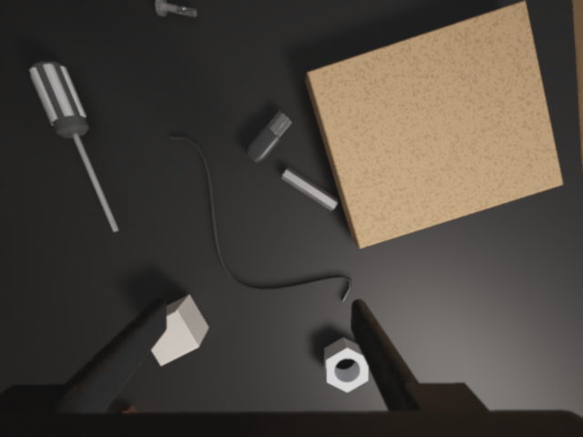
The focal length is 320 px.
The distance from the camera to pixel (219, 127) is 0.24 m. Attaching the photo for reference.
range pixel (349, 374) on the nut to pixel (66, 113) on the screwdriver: 0.286 m
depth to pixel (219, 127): 0.24 m
